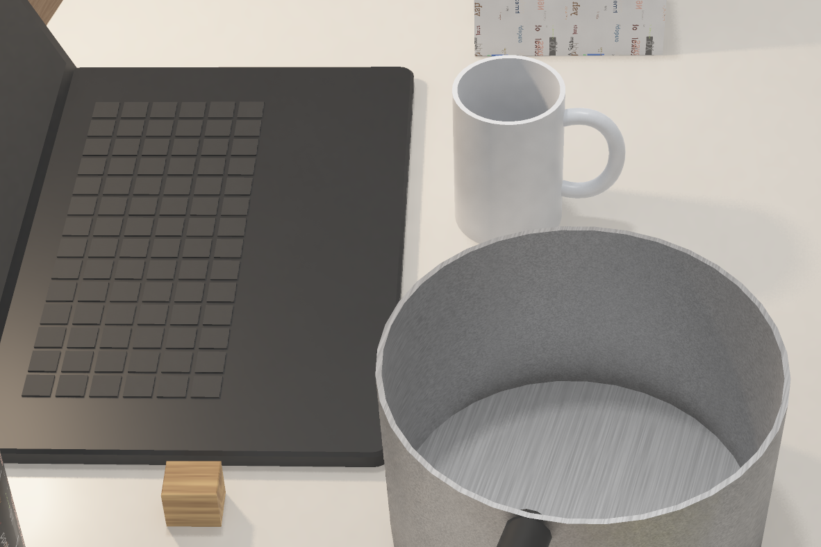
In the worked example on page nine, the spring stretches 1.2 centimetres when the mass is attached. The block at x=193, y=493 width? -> 3.3 centimetres
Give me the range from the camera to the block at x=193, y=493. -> 100.7 centimetres
